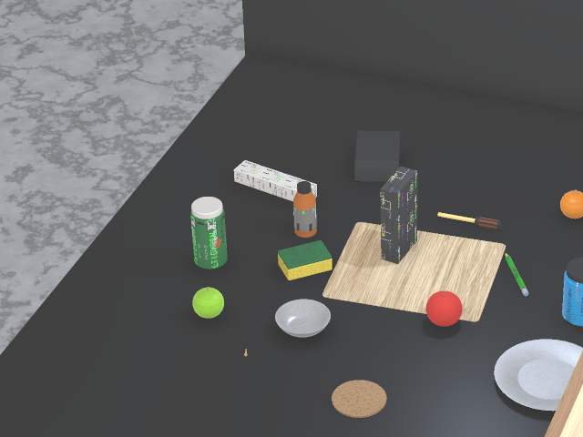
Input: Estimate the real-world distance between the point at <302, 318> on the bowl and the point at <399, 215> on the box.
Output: 0.3 metres
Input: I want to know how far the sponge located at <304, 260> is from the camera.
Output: 3.9 metres
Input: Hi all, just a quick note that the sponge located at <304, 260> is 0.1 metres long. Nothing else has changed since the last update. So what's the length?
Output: 0.1 metres
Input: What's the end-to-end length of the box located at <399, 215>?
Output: 0.2 metres
